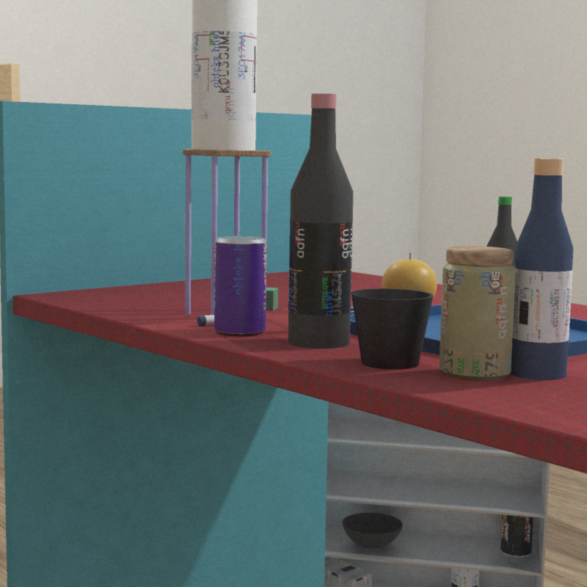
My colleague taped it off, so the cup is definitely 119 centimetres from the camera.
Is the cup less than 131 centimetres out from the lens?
Yes
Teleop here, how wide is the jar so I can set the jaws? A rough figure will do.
Approx. 8 centimetres
